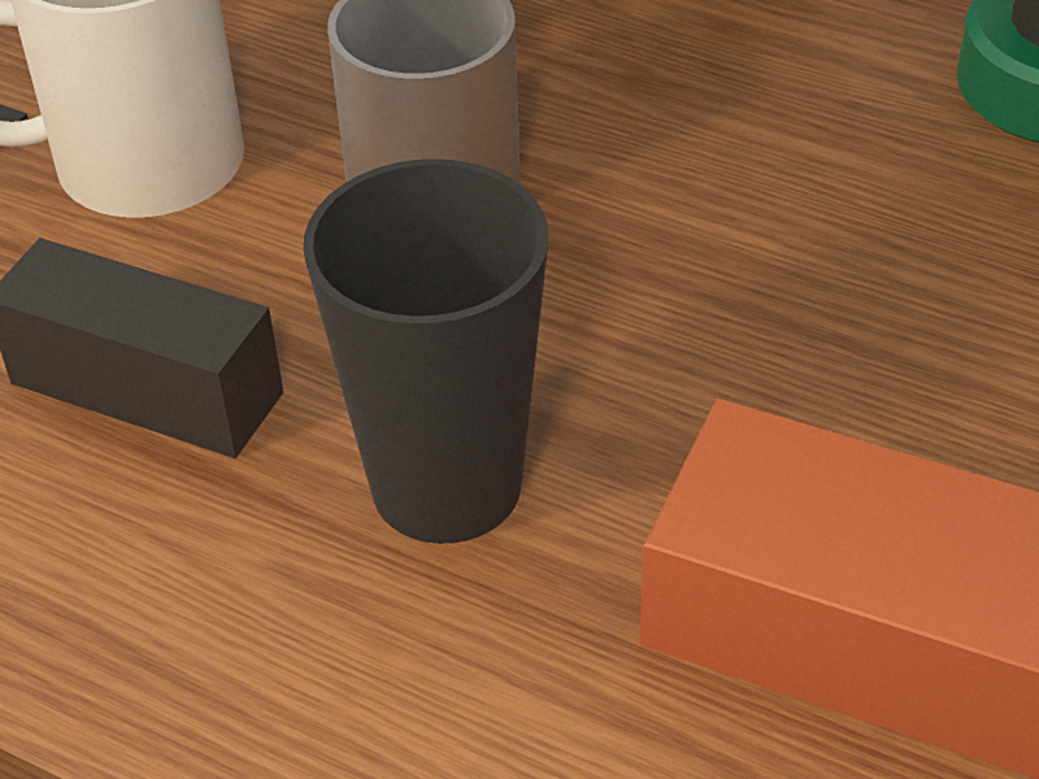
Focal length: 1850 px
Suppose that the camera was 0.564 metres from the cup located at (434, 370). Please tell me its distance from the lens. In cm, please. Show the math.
Depth = 56.4 cm, as given
No estimate is needed, so the answer is 56.4 cm.
